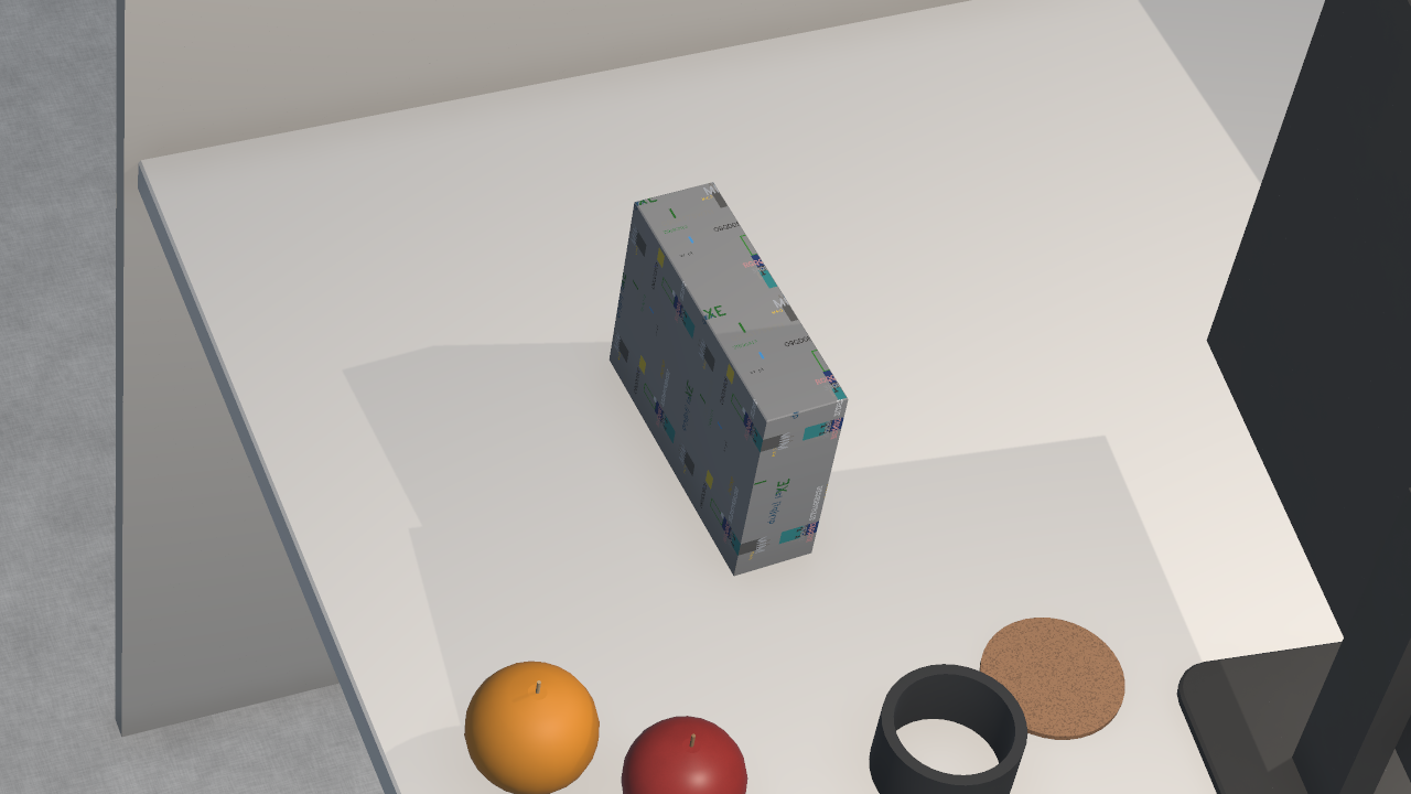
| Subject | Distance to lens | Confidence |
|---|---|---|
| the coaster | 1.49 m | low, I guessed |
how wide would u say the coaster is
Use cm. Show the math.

Depth ≈ 227.7 cm
Opposite edges: (1016, 622), (1099, 730)
Apparent span = √((1099 - 1016)² + (730 - 622)²) = 136 px
Focal length ≈ 3560 px
Real span = depth × apparent span / focal length = 227.7 × 136 / 3560 = 8.7 cm
